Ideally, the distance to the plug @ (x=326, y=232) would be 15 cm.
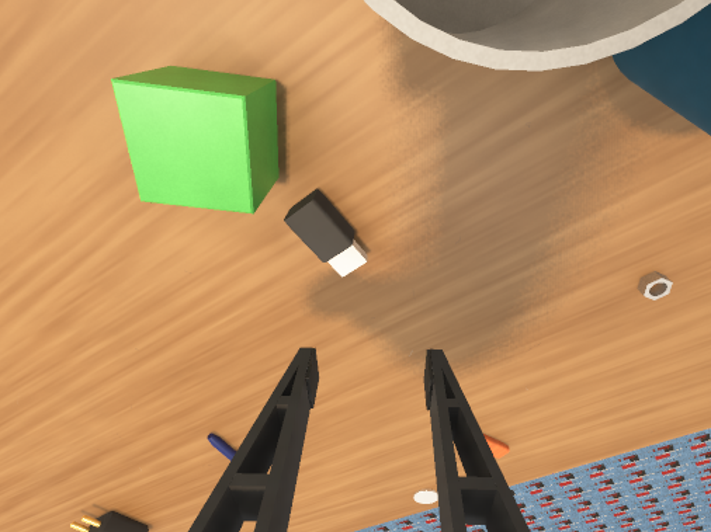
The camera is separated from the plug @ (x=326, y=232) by 17.8 cm.
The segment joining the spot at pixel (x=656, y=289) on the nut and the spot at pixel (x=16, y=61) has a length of 31.2 cm.
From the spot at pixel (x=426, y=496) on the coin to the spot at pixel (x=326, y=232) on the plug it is 26.8 cm.
